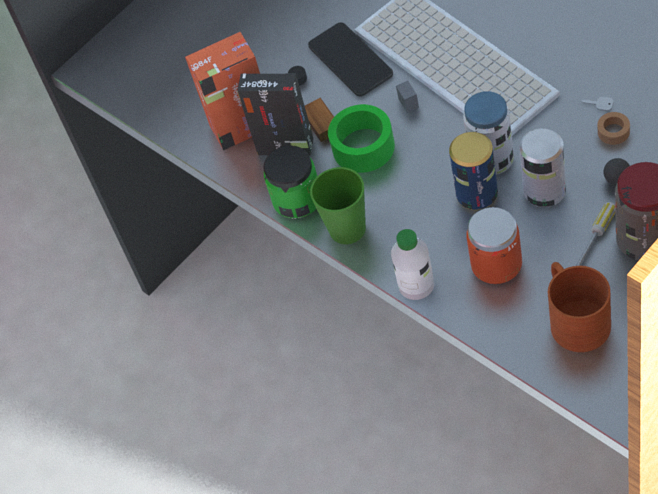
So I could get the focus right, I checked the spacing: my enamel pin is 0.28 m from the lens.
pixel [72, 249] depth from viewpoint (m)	3.47
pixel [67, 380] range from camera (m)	3.29
